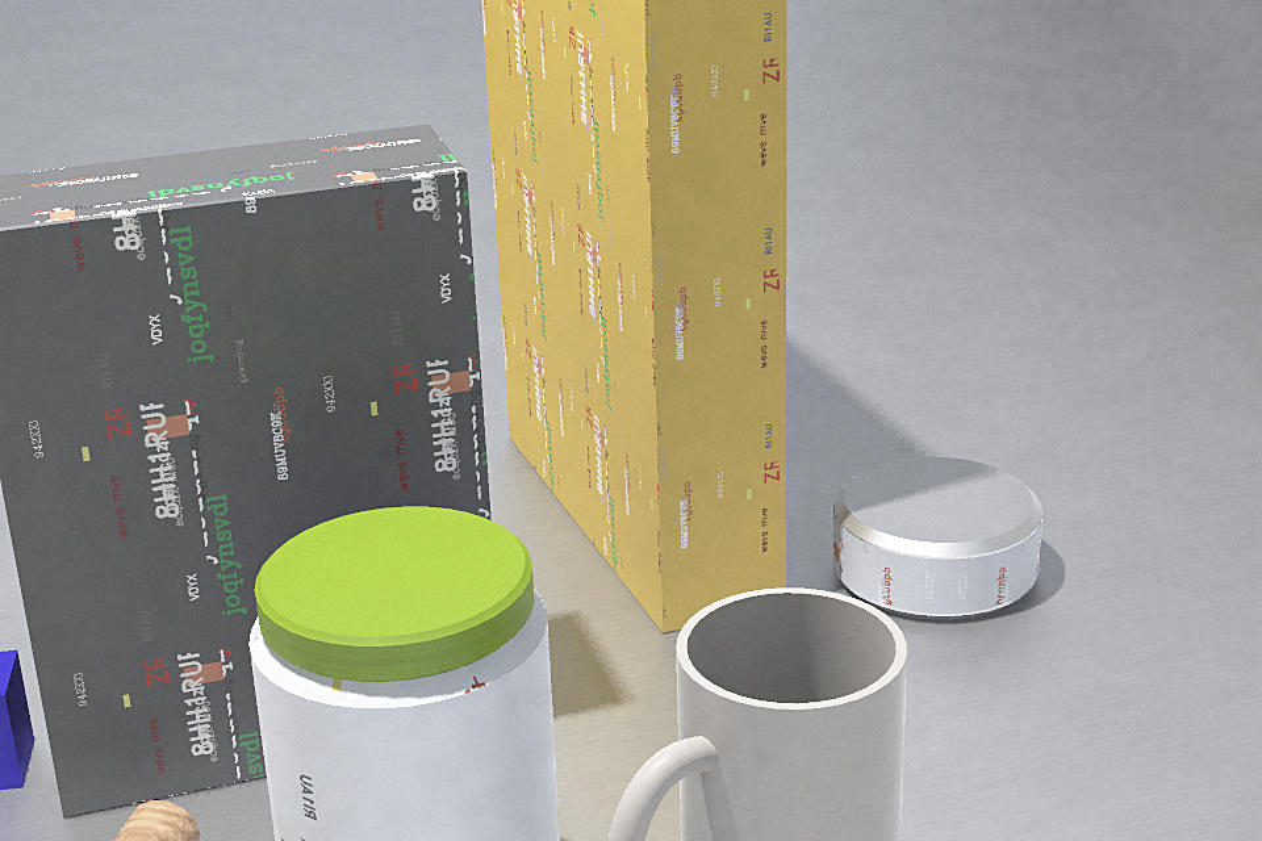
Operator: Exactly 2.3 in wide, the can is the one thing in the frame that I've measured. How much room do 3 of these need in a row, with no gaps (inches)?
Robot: That comes to 6.9 in.
